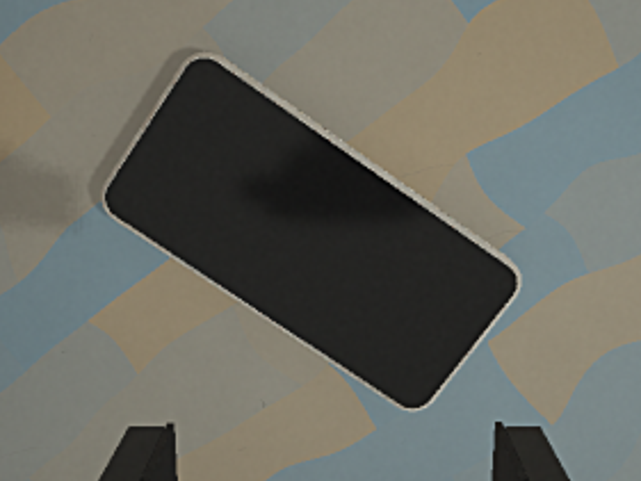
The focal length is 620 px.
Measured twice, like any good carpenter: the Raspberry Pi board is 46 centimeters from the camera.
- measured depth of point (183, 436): 25 centimeters
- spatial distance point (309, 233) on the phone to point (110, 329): 9 centimeters
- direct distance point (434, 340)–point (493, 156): 7 centimeters
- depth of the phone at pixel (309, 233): 22 centimeters
